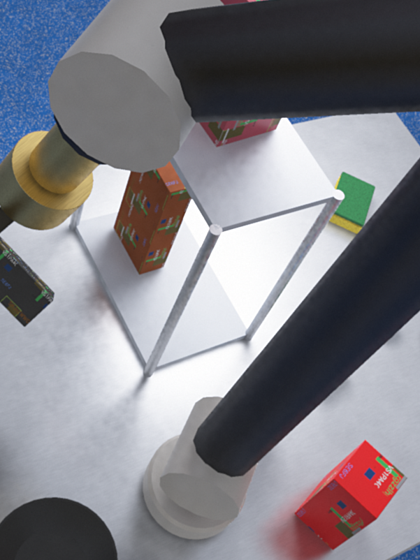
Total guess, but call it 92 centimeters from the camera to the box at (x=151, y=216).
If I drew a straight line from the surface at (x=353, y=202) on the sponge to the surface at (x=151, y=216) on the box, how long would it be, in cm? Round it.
39
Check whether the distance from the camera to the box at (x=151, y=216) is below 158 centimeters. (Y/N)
Y.
